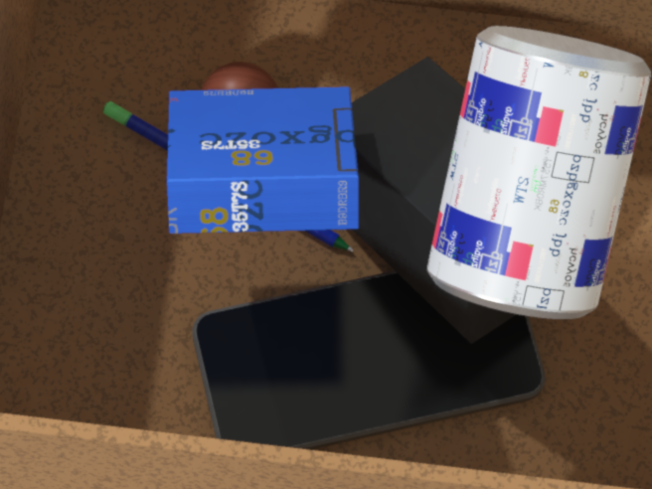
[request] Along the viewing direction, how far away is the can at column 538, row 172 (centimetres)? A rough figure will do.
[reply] 98cm
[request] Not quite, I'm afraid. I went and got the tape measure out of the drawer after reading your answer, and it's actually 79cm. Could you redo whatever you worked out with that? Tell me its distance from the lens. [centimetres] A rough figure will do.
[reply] 79cm
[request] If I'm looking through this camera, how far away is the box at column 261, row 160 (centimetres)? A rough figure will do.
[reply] 84cm
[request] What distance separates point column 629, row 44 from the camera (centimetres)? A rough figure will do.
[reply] 97cm
